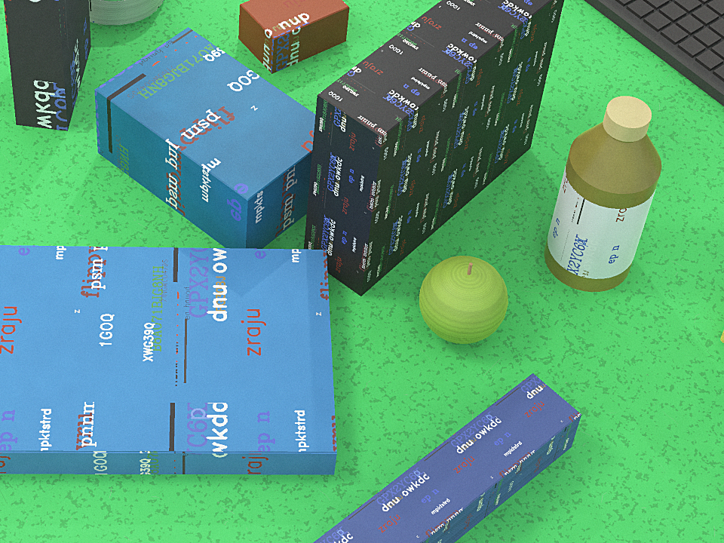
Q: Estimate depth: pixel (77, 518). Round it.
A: 42 inches
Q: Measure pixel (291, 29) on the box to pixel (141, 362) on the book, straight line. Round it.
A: 13 inches
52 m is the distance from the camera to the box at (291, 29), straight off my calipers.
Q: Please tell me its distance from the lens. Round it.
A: 52 m can't be right. It looks like about 52 inches.
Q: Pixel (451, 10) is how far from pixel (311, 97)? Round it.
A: 8 inches
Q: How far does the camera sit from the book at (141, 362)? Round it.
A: 44 inches
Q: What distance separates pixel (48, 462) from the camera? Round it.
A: 43 inches
